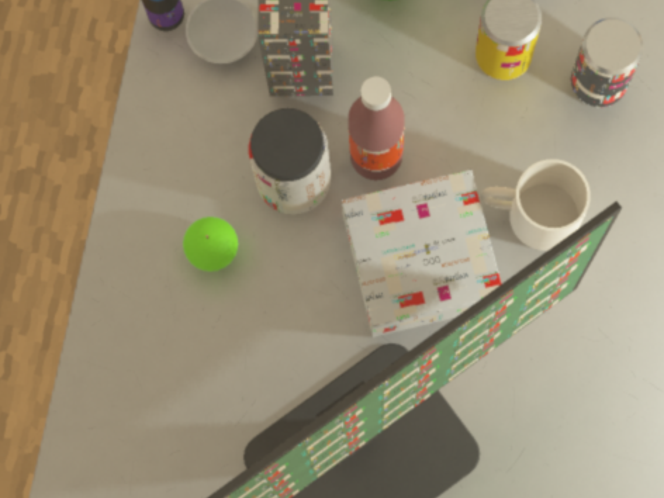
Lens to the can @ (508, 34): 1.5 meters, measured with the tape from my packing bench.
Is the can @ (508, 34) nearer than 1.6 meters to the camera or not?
Yes

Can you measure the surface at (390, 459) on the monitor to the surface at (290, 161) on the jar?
0.3 meters

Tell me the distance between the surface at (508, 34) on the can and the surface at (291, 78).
0.2 meters

